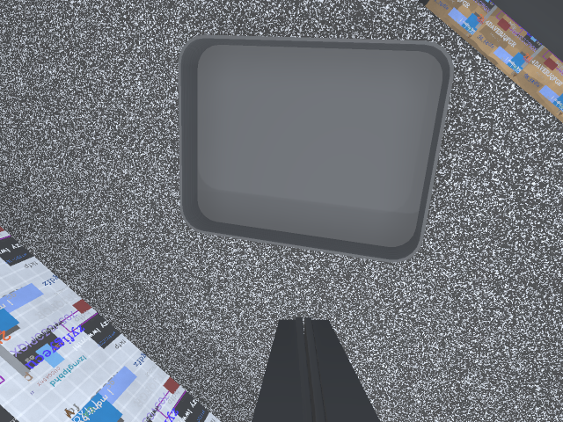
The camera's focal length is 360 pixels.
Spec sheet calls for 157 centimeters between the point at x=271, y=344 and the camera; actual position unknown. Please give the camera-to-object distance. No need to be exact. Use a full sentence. The point at x=271, y=344 sits 47 centimeters from the camera.
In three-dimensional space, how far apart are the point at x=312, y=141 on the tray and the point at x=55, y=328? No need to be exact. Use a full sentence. The Euclidean distance from the point at x=312, y=141 on the tray to the point at x=55, y=328 measures 54 centimeters.
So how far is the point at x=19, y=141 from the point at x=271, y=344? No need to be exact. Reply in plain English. Straight-line distance, the point at x=19, y=141 to the point at x=271, y=344: 43 centimeters.
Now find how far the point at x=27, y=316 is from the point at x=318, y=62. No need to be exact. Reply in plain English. Straight-line distance, the point at x=318, y=62 to the point at x=27, y=316: 60 centimeters.
